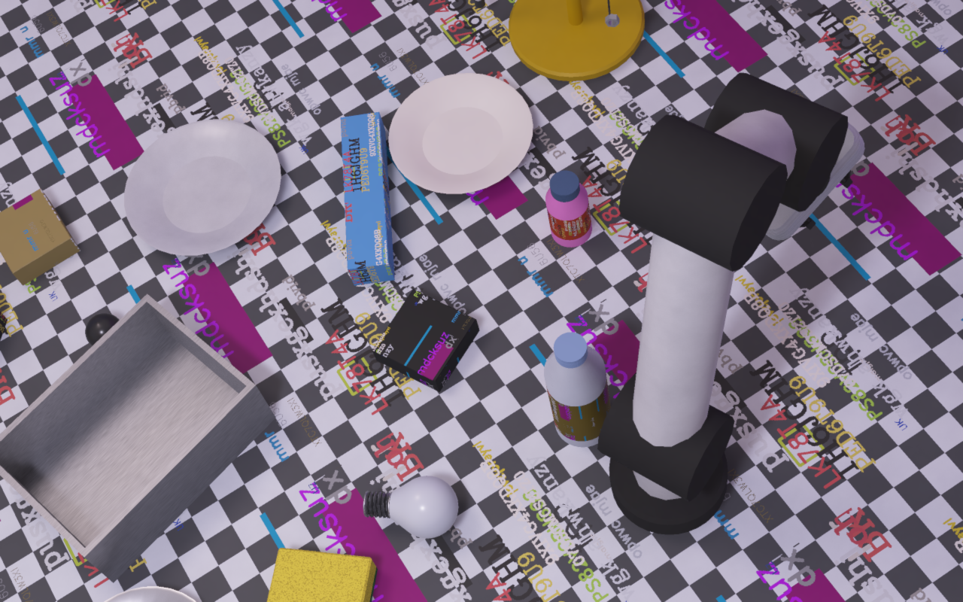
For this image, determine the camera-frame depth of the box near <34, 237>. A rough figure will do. In camera coordinates, the box near <34, 237> has a depth of 1.6 meters.
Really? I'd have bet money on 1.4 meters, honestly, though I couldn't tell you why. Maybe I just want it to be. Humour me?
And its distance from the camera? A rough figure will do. The depth of the box near <34, 237> is 1.6 meters.
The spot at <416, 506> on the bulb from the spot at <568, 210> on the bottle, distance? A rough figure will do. Measured in 3D, the distance from the spot at <416, 506> on the bulb to the spot at <568, 210> on the bottle is 0.3 meters.
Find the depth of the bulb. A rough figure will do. The distance from the camera to the bulb is 1.4 meters.
